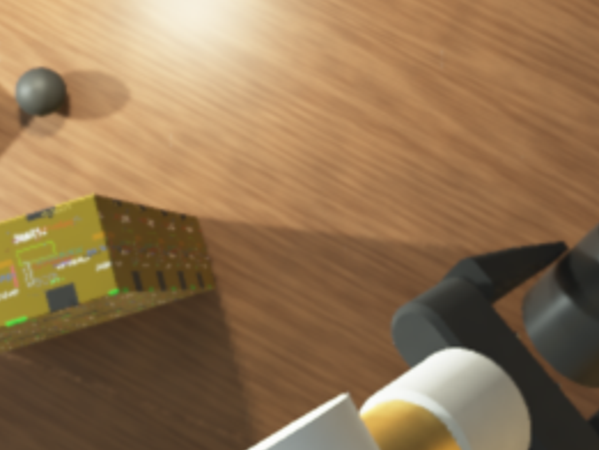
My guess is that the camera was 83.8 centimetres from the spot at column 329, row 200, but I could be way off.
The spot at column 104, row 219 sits 75.2 centimetres from the camera.
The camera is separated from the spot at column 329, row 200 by 101.4 centimetres.
